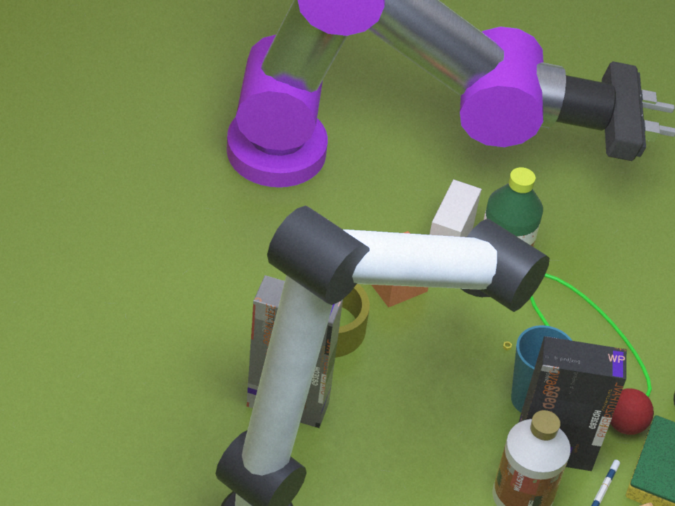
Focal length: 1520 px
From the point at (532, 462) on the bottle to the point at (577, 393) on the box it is 0.3 feet.
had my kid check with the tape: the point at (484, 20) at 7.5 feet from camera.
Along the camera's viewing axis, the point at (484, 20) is 7.5 feet out.
